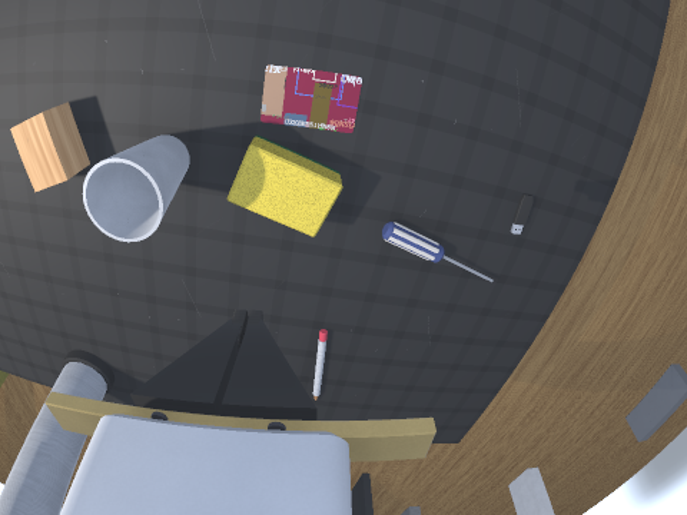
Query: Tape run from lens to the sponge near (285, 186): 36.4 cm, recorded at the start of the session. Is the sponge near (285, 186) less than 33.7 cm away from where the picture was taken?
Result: No
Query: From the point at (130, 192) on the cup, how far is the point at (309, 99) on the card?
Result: 20.3 cm
